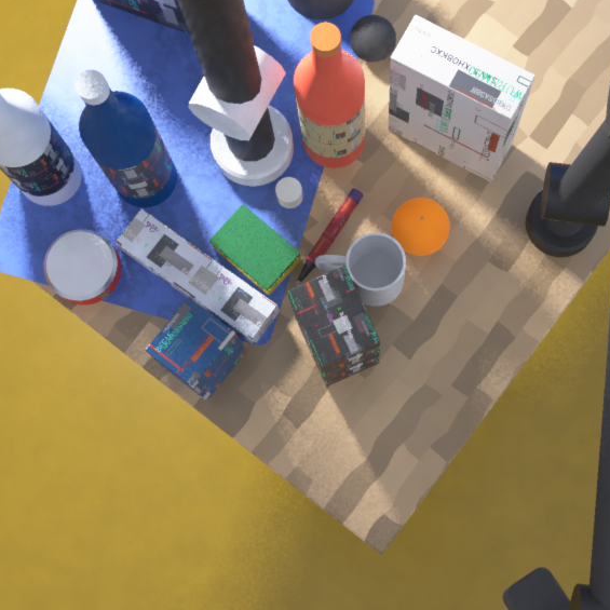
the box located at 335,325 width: 0.07 m.
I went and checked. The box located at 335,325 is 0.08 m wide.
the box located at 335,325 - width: 0.08 m.
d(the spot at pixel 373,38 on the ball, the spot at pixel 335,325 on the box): 0.43 m.
